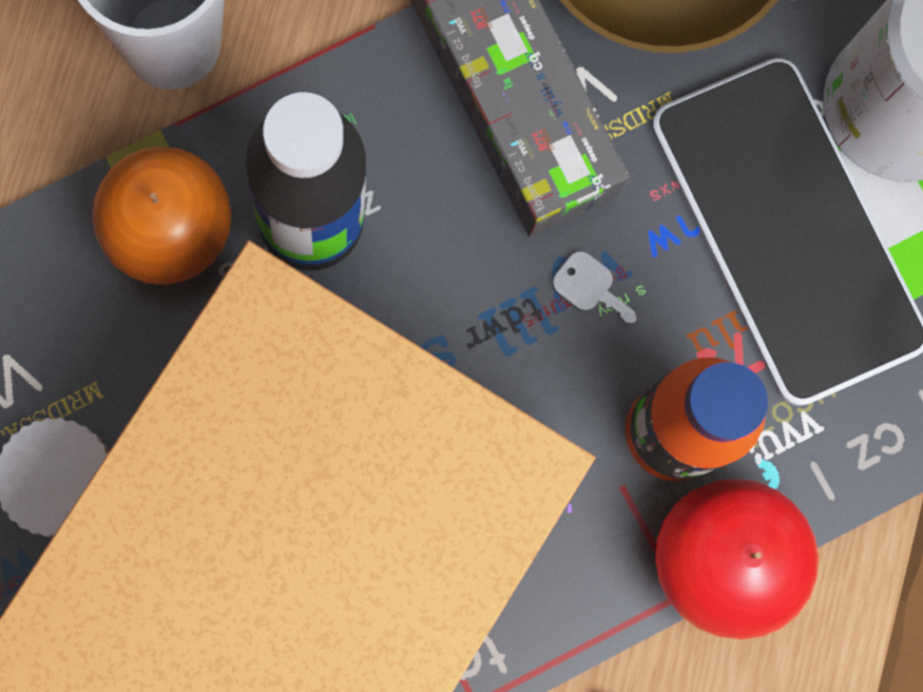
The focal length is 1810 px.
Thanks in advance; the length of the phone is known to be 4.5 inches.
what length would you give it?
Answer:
4.5 inches
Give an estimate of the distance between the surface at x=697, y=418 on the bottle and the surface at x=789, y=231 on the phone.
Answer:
About 4.8 inches
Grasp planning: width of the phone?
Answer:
About 2.2 inches
